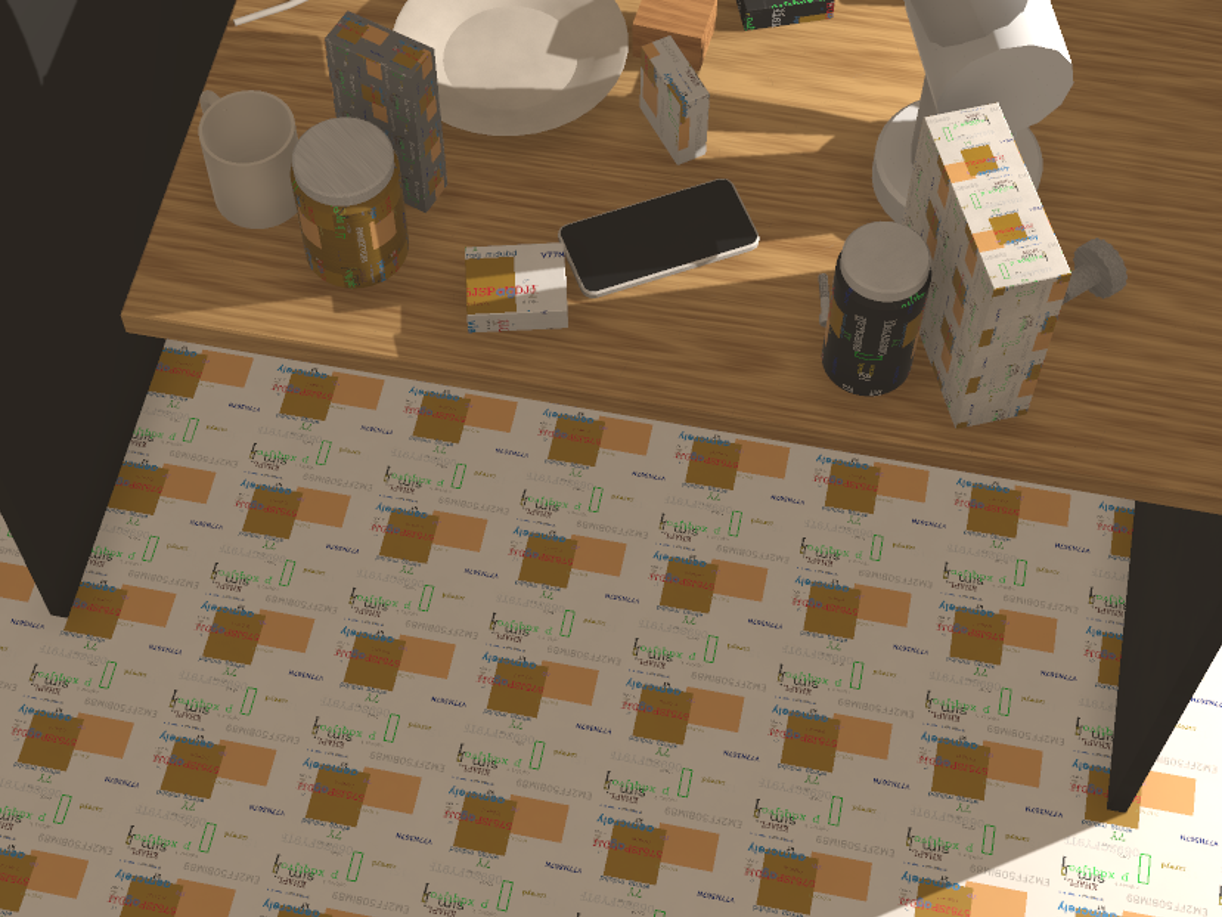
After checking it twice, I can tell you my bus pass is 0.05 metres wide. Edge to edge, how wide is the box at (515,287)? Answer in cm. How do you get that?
Depth ~ 179.0 cm
Edge pixels: (467, 290), (565, 285)
Size in the image = sqrt((565 - 467)**2 + (290 - 285)**2) = 98 px
Focal length ~ 2170 px
Physical size = depth * size in the image / focal length = 179.0 * 98 / 2170 = 8.1 cm
